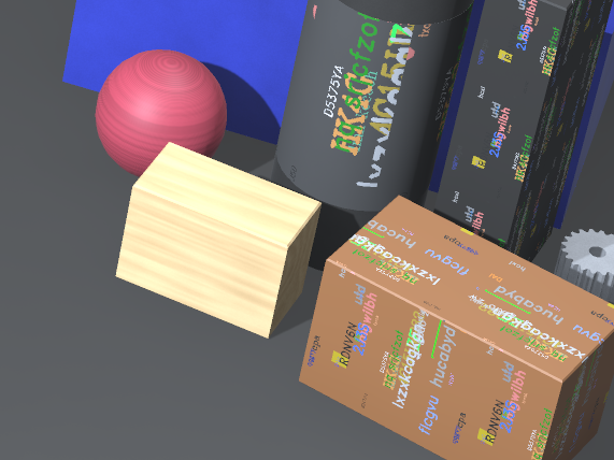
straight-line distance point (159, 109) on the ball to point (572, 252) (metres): 0.2
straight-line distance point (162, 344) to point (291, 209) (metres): 0.1
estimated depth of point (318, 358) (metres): 2
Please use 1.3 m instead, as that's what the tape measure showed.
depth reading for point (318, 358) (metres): 1.3
